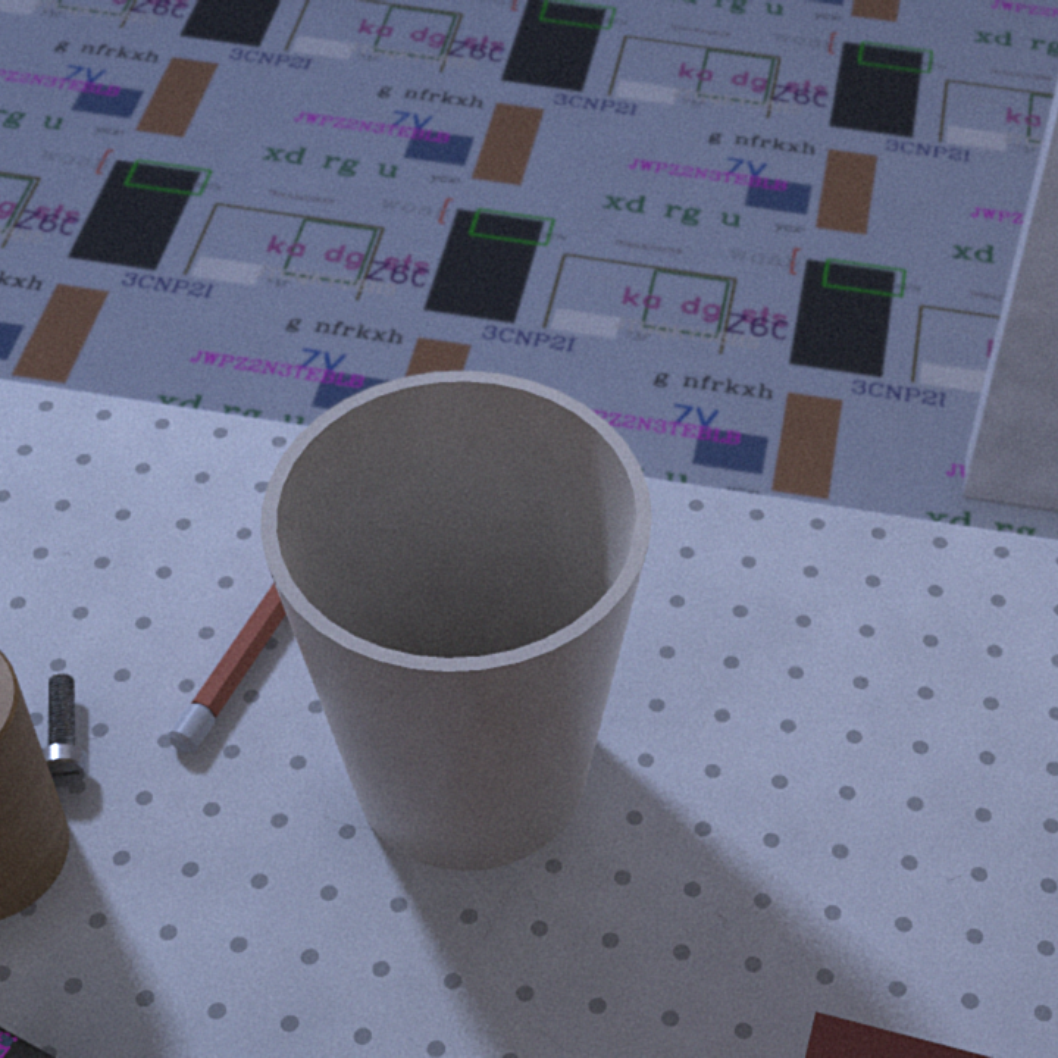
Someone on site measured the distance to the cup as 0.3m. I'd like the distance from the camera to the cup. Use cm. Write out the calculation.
Depth ~ 30.0 cm (your figure)
No estimate is needed, so the answer is 30.0 cm.
